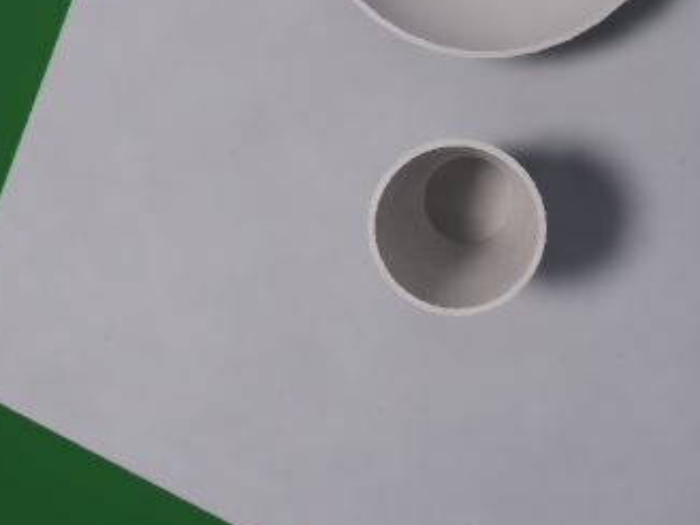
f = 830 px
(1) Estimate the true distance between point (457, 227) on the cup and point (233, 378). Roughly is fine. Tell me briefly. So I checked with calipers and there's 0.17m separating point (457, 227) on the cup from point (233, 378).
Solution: A string stretched from point (457, 227) on the cup to point (233, 378) would measure 0.17m.
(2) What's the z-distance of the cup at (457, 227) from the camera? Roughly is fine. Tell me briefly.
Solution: The depth of the cup at (457, 227) is 0.47m.
